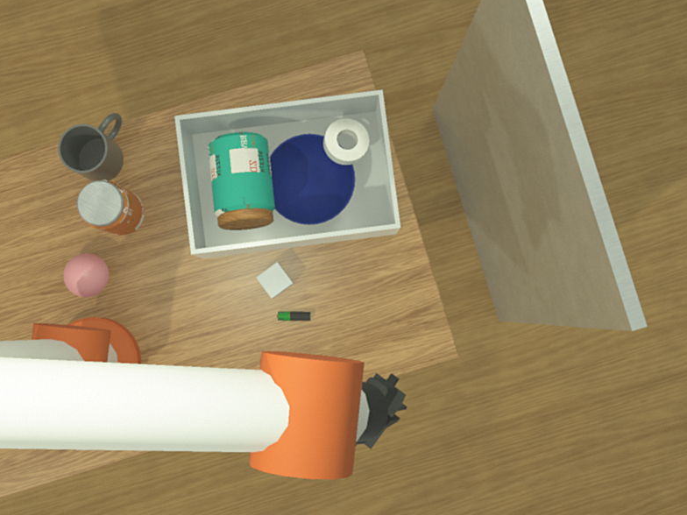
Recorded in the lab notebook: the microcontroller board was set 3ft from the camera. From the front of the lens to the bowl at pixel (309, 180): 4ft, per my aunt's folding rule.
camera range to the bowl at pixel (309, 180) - 4ft.
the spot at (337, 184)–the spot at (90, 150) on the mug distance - 1ft.
